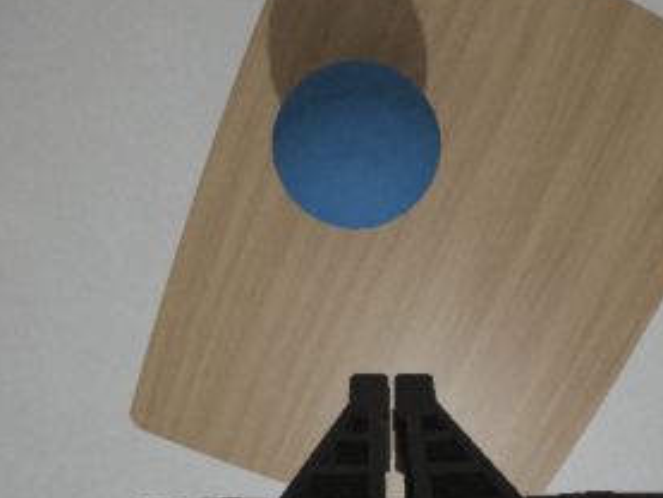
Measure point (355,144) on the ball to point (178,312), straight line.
0.149 metres
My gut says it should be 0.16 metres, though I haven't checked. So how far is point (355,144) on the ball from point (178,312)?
0.149 metres
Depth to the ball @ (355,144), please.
0.233 metres
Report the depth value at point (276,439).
0.357 metres
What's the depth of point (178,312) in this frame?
0.334 metres
